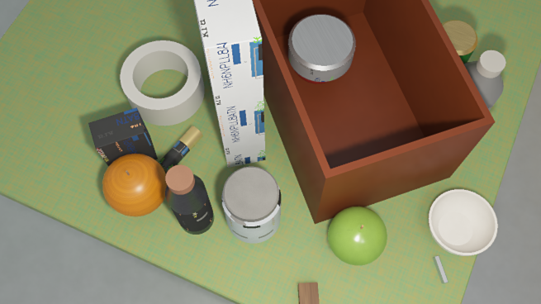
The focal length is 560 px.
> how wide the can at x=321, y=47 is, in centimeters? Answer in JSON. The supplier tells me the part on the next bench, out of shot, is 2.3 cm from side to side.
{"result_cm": 8.3}
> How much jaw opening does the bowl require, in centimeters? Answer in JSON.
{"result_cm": 8.6}
